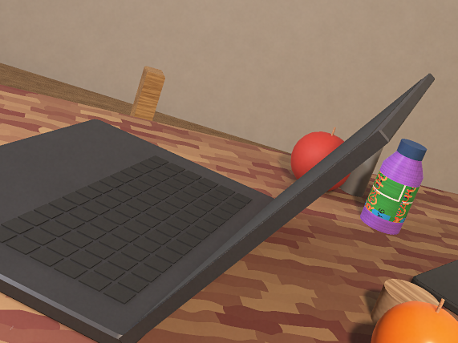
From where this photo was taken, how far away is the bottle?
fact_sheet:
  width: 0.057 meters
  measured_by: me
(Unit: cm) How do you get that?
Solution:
Actual size ≈ 5.7 cm (given)
Edge pixels: (376, 177), (416, 194)
Size in the image = √((416 - 376)² + (194 - 177)²) = 43 px
Focal length ≈ 700 px
Depth = focal length · actual size / size in the image = 700 · 5.7 / 43 = 92.8 cm
